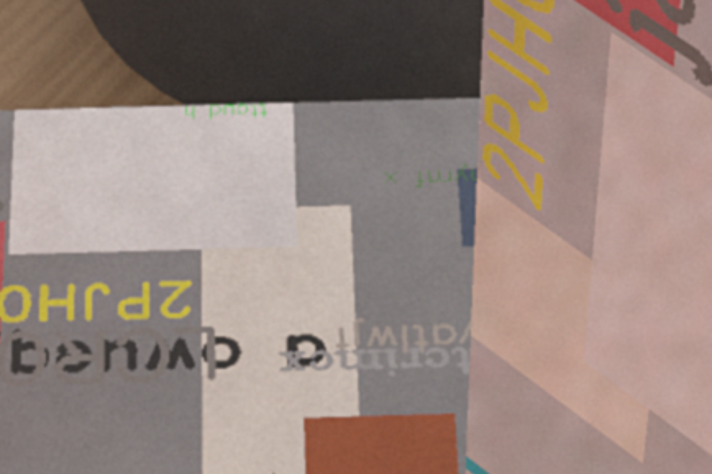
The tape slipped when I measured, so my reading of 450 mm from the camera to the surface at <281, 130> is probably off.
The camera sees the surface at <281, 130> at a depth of 452 mm.
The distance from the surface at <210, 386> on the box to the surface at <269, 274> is 19 mm.
